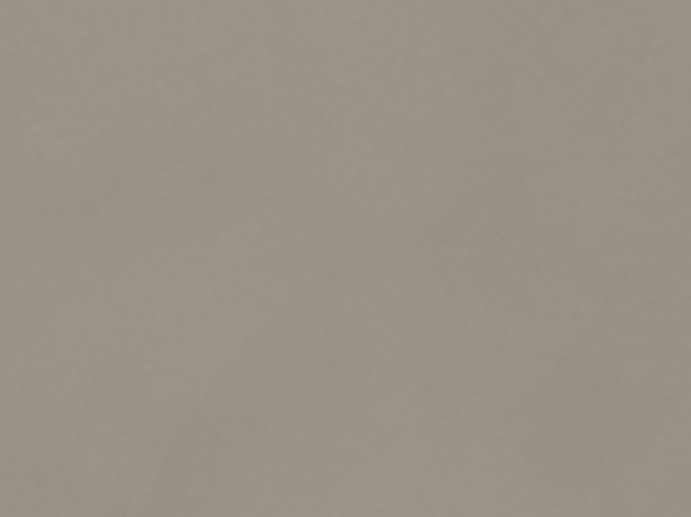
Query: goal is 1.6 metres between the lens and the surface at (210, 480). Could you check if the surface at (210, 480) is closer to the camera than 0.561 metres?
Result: Yes
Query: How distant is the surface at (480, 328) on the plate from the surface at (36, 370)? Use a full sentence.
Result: The distance from the surface at (480, 328) on the plate to the surface at (36, 370) is 0.047 metres.
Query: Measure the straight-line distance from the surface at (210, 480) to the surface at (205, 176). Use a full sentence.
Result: The Euclidean distance from the surface at (210, 480) to the surface at (205, 176) measures 0.035 metres.
